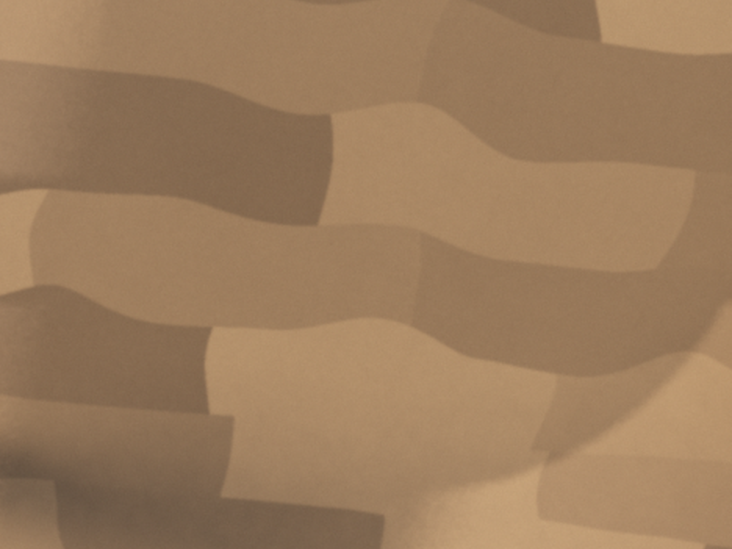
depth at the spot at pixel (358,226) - 10.1 centimetres.
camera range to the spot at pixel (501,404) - 11.1 centimetres.
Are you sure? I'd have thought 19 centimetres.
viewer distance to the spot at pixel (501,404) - 11.1 centimetres.
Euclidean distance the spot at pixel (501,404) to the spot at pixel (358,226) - 2.7 centimetres.
